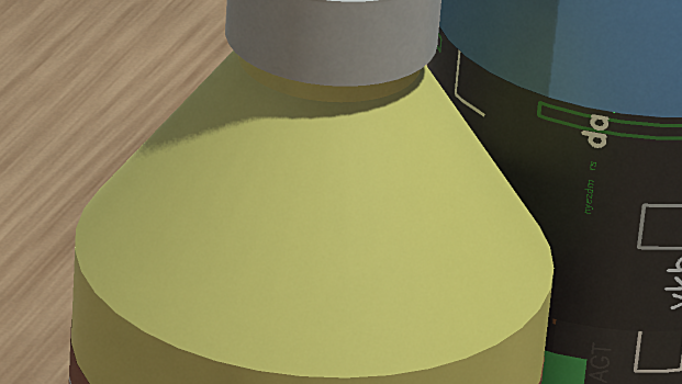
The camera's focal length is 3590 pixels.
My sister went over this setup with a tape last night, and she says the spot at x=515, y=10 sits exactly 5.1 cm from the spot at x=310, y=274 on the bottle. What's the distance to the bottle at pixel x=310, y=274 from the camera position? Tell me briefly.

39.3 cm.

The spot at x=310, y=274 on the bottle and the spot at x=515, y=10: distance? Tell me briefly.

Straight line: 5.1 cm.

